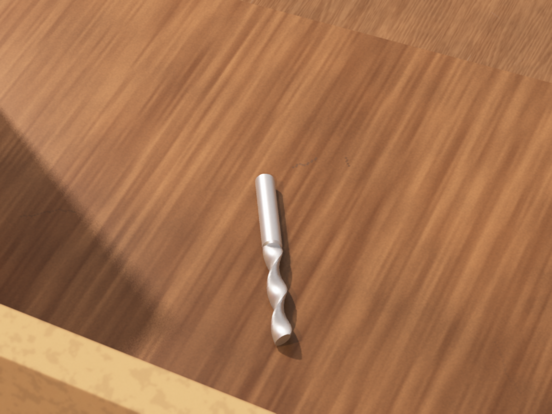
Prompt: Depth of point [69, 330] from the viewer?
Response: 525 mm

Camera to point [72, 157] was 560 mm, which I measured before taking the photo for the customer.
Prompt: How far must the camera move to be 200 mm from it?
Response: 360 mm

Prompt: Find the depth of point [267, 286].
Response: 514 mm

